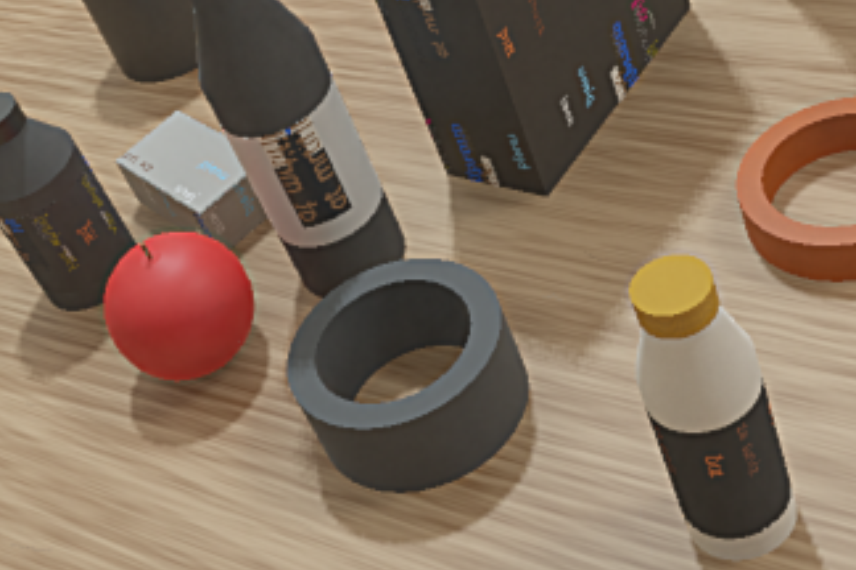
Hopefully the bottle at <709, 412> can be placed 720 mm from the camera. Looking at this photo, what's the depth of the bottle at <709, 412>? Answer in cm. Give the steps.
Physical span ≈ 4.3 cm
Opposite edges: (654, 425), (764, 388)
Span in the image = √((764 - 654)² + (425 - 388)²) = 116 px
Focal length ≈ 1660 px
Depth = focal length × physical span / span in the image = 1660 × 4.3 / 116 = 61.5 cm
